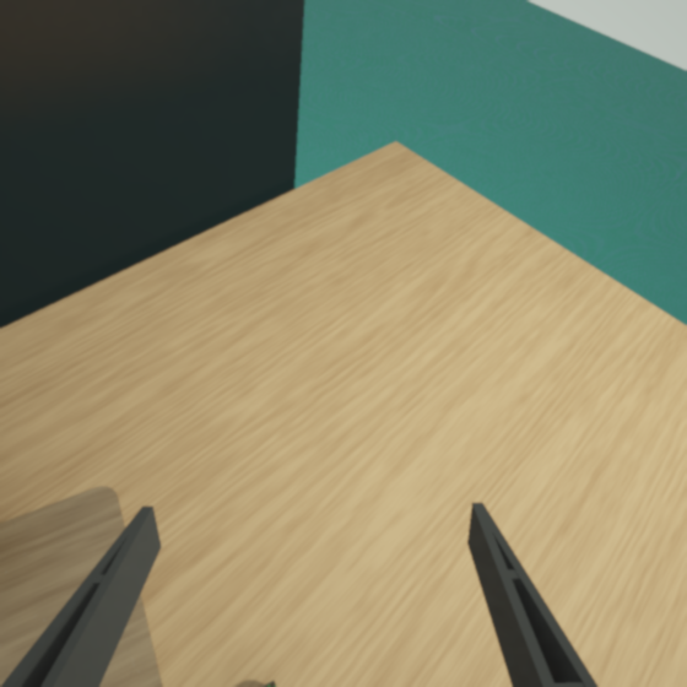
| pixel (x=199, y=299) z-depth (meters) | 0.494 |
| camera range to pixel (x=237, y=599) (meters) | 0.336 |
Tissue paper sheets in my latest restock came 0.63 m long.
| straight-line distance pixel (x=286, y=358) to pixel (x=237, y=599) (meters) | 0.213 |
